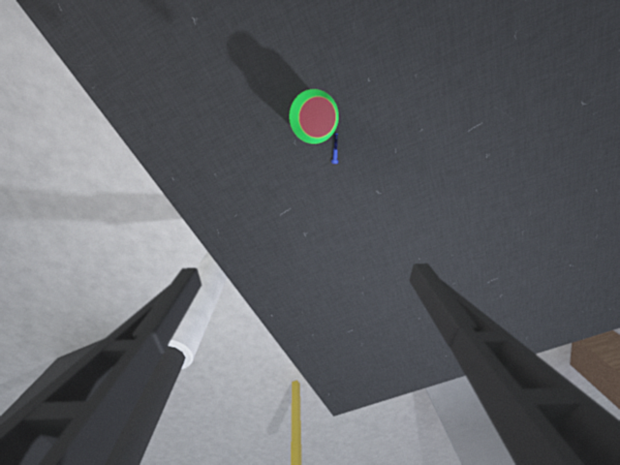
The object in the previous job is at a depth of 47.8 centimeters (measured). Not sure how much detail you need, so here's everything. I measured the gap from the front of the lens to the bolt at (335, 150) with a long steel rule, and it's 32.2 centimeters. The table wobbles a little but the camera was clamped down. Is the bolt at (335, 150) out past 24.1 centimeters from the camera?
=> Yep
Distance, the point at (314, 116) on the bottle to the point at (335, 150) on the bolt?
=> It comes to 13.8 centimeters.
